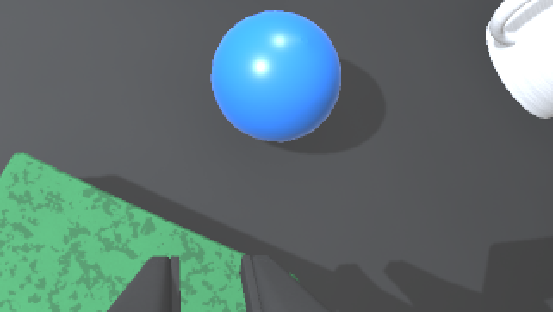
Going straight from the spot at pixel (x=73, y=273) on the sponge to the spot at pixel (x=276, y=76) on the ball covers 10.2 centimeters.
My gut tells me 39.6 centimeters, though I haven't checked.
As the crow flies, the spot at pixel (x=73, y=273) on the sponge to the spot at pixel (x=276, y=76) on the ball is 10.2 centimeters.
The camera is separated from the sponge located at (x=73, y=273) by 14.3 centimeters.
